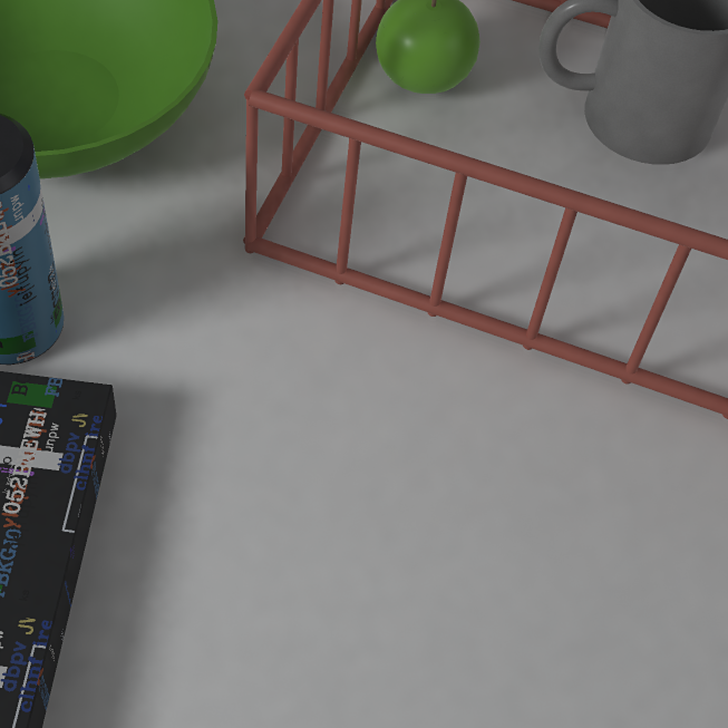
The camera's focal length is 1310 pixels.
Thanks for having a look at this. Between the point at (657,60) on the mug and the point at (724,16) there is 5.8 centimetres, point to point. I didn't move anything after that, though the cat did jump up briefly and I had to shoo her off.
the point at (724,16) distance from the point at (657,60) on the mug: 5.8 centimetres
